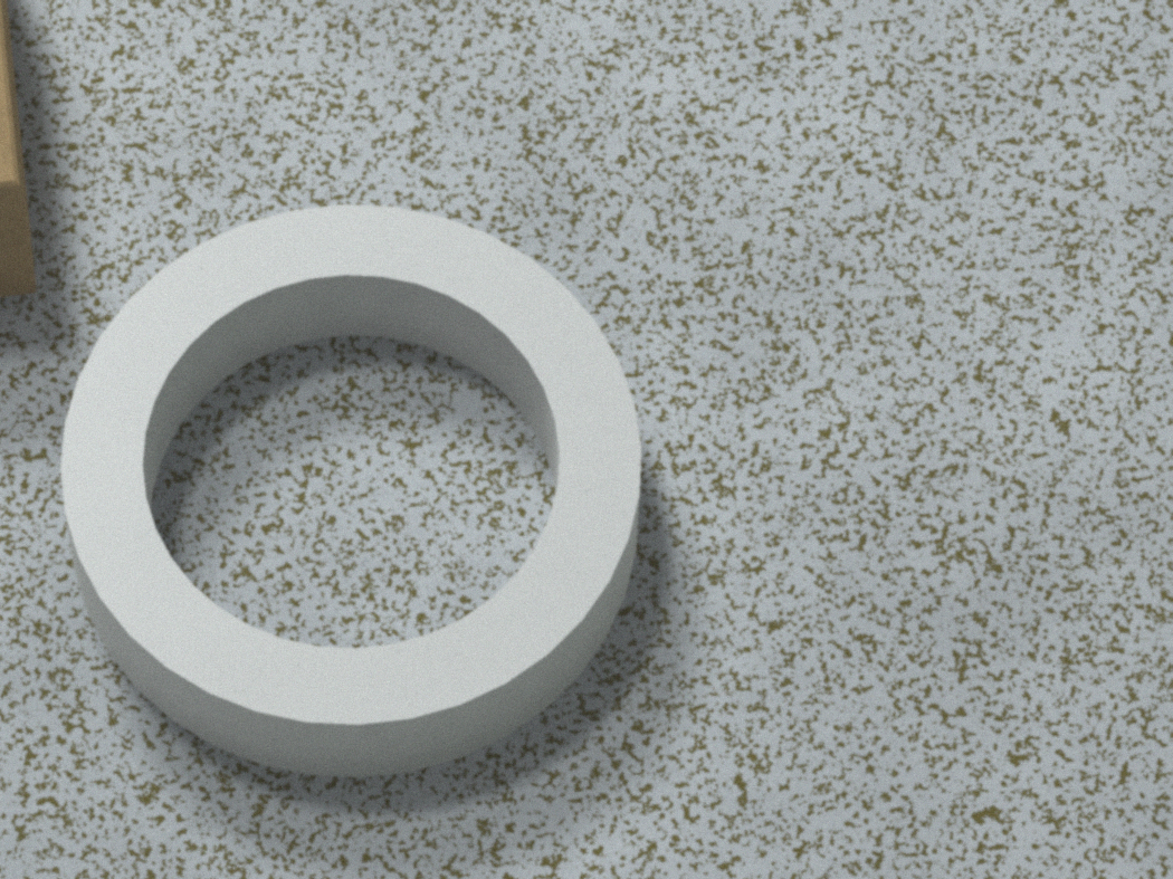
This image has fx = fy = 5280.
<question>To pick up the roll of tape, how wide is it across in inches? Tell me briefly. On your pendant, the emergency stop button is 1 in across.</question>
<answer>Around 4.1 in, I'd say.</answer>
